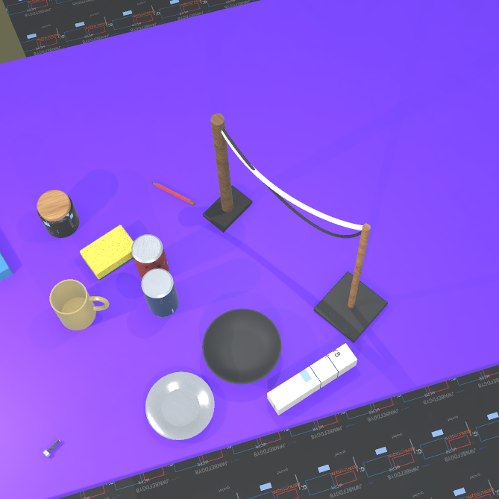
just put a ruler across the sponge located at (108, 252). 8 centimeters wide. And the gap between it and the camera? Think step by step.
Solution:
Real size = 8.0 cm (your figure)
Endpoints: (100, 238), (119, 266)
Apparent size = √((119 − 100)² + (266 − 238)²) = 34 px
Focal length ≈ 930 px
Distance = focal length × real size / apparent size = 930 × 8.0 / 34 = 218.8 cm
